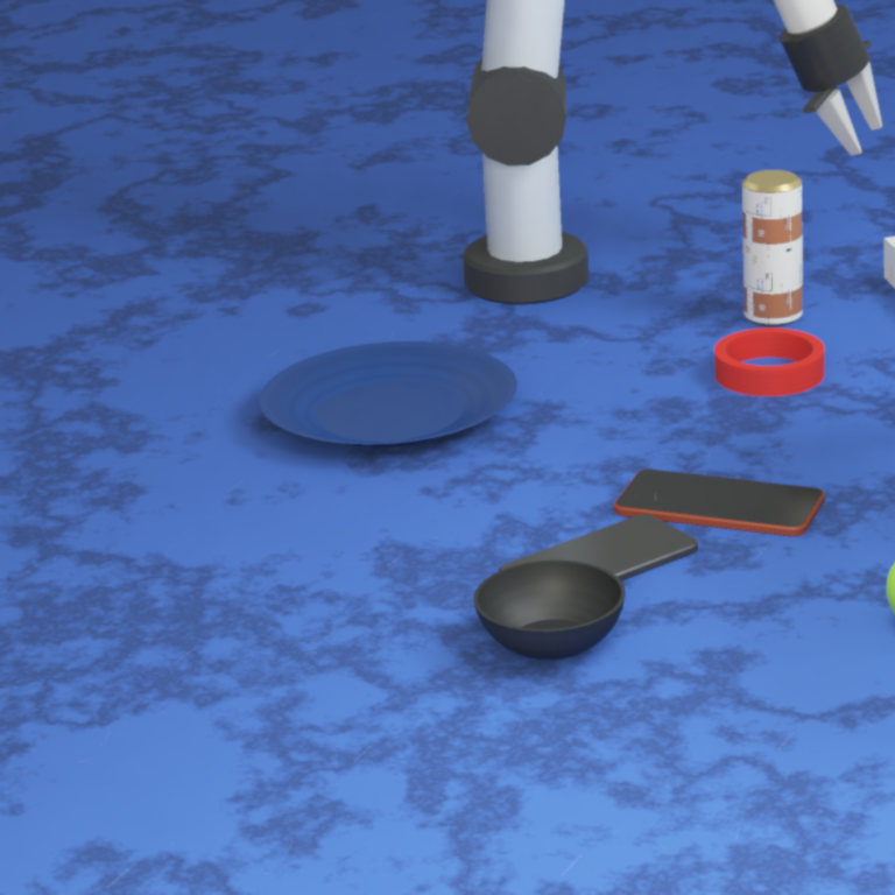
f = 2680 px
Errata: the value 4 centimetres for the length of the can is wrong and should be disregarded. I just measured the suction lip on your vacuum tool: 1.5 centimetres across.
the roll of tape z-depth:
227 centimetres
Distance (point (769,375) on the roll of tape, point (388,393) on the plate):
33 centimetres
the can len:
14 centimetres
